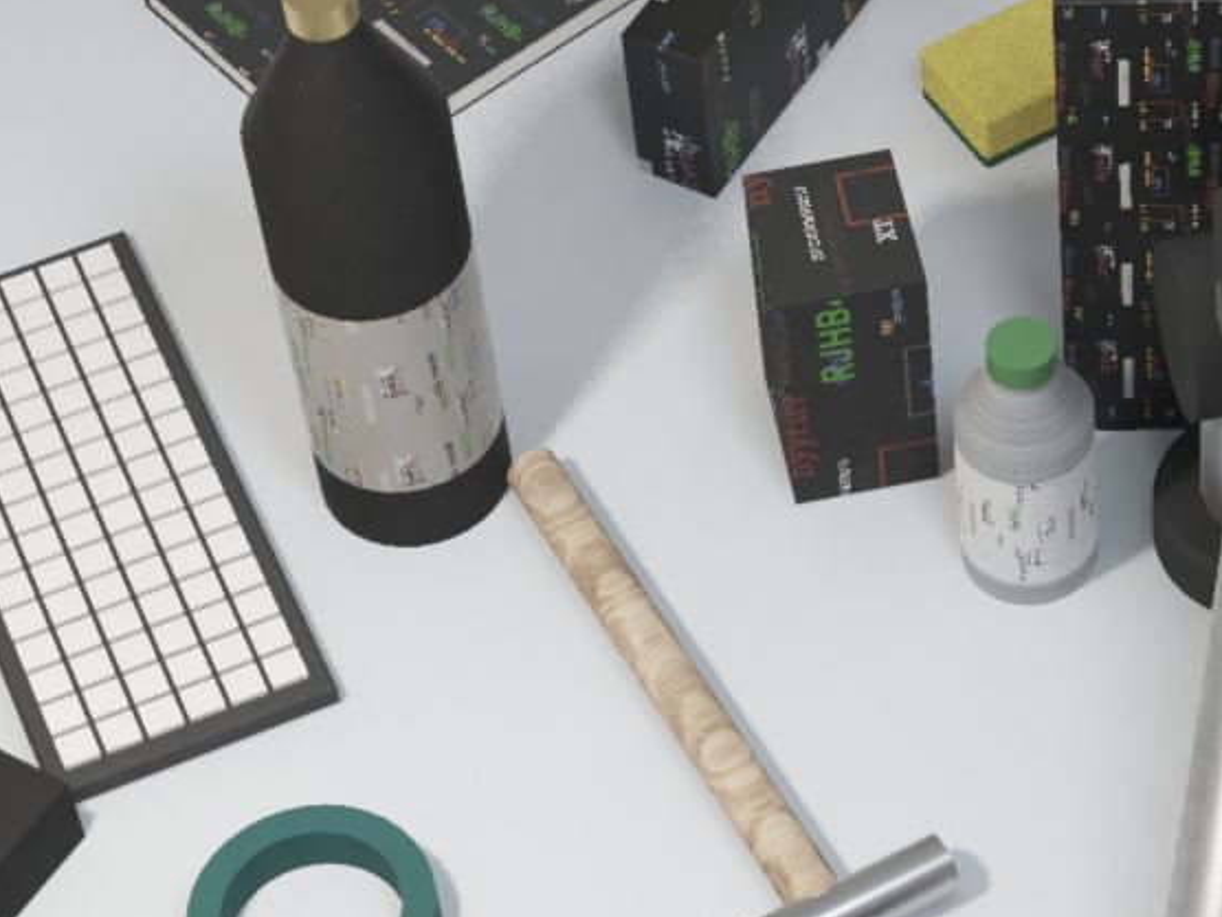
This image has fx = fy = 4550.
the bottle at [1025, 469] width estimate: 0.2 ft
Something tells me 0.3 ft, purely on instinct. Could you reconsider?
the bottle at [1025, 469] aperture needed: 0.2 ft
